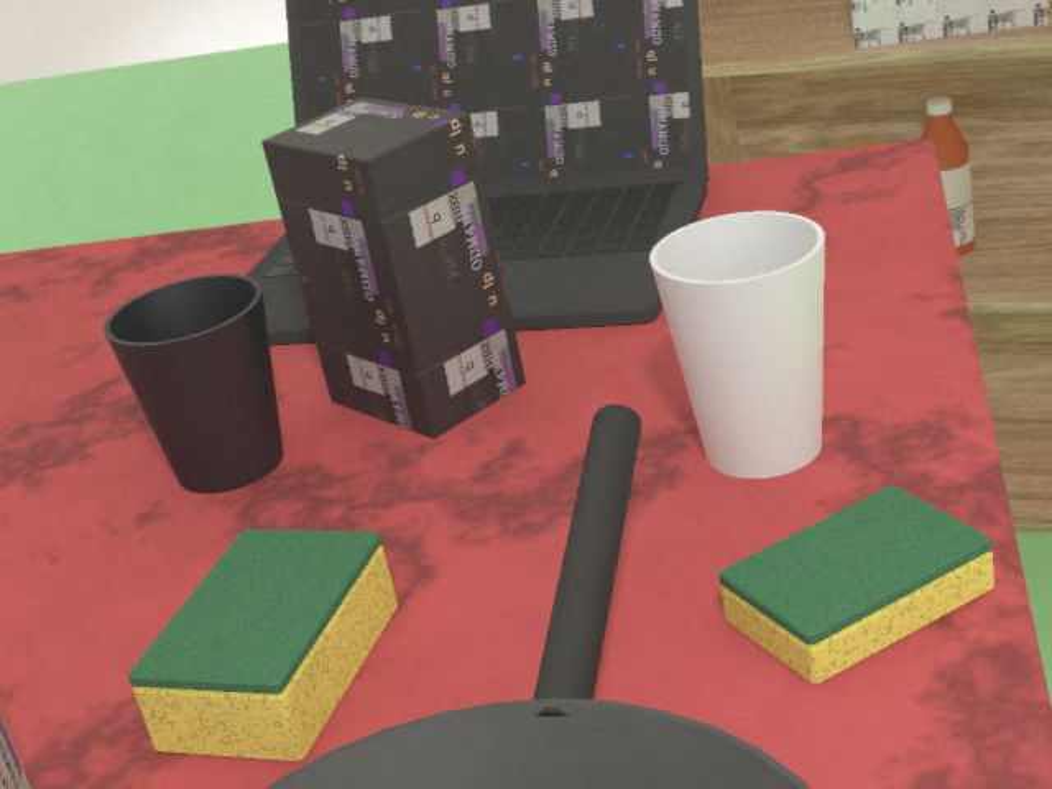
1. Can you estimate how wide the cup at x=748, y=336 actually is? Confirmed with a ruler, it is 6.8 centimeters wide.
6.8 centimeters
